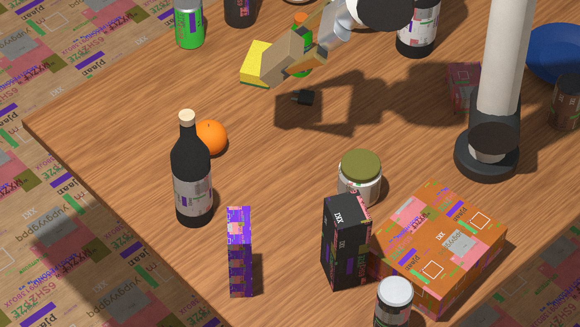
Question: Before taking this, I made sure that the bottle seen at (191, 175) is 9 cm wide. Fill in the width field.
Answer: 9 cm.

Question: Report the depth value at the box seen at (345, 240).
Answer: 257 cm.

